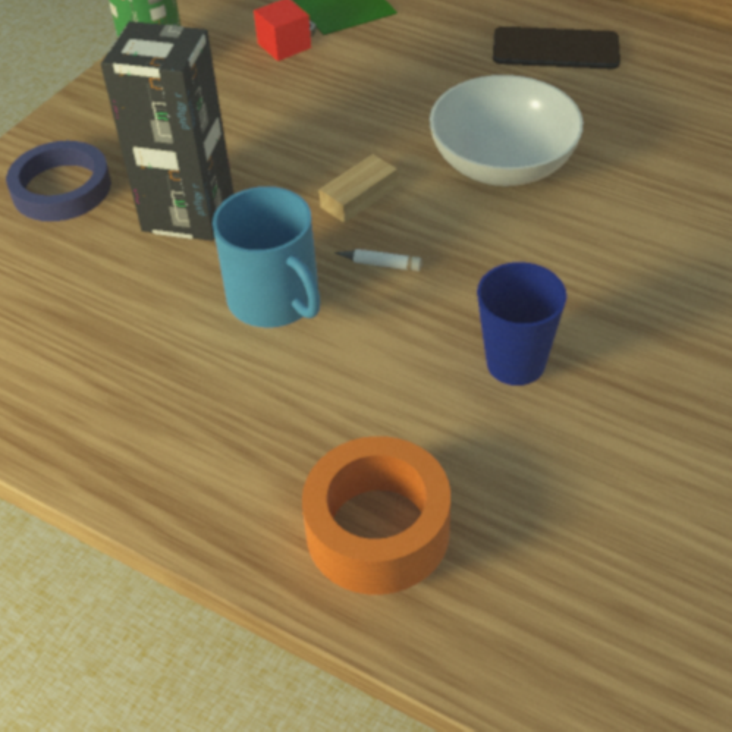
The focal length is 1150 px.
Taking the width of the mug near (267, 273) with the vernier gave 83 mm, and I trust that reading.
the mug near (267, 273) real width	83 mm
